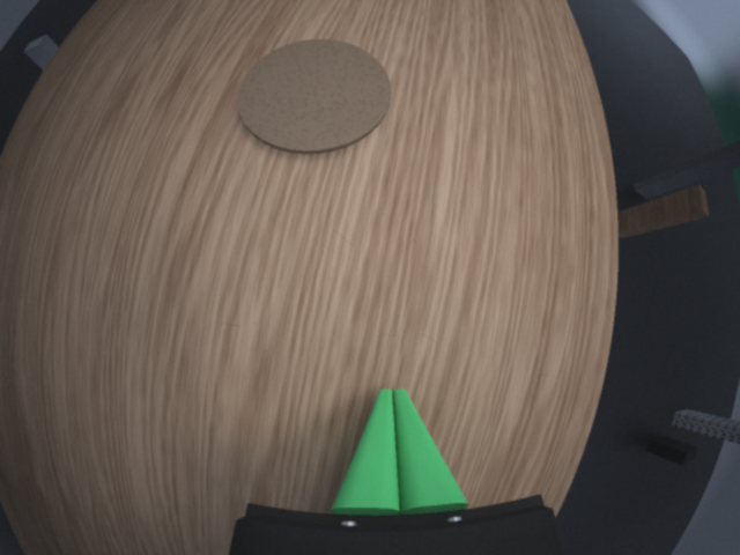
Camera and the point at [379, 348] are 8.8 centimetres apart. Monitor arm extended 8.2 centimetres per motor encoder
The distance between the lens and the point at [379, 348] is 8.8 centimetres.
